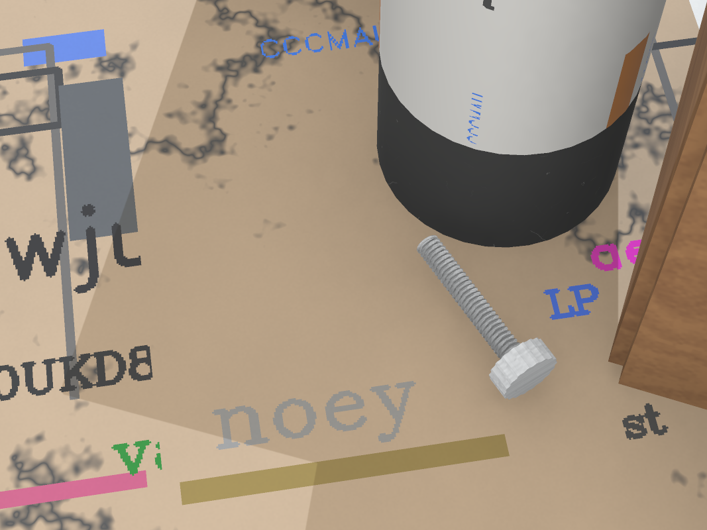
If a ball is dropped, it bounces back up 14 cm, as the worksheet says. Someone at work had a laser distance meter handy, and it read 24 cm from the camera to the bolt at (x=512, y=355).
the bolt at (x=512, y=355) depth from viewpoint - 24 cm
